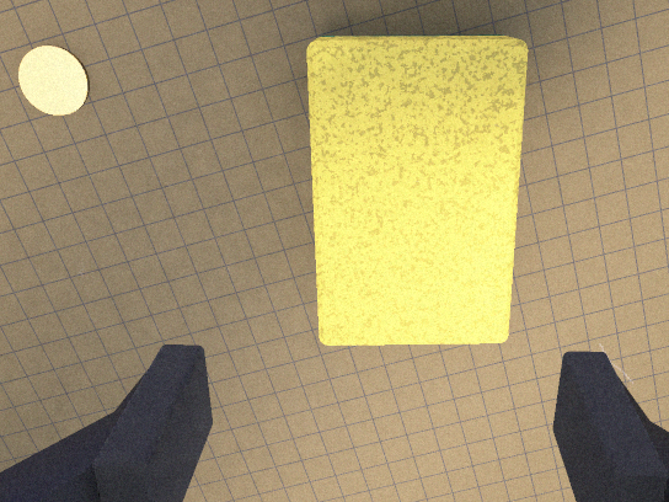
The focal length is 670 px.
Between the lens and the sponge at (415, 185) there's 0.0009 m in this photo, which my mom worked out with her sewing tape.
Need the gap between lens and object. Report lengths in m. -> Roughly 0.217 m. The 0.0009 m figure must have the wrong number or unit.
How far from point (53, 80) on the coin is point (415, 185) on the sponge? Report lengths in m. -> About 0.132 m
